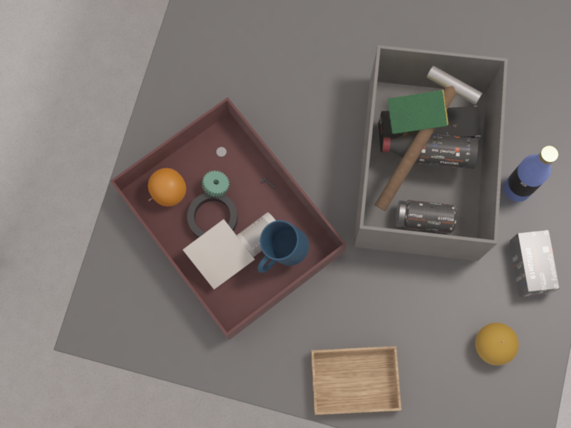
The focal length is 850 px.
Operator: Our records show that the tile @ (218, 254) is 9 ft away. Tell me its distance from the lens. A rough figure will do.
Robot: 9 ft.
